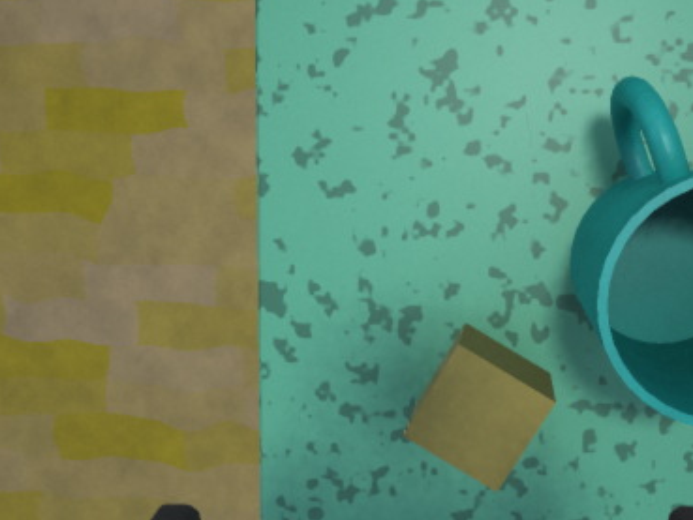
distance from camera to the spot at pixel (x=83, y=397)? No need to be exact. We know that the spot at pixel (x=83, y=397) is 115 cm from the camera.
115 cm
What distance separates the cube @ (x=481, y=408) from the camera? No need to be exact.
around 30 cm
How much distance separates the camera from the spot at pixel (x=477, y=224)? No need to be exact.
around 34 cm
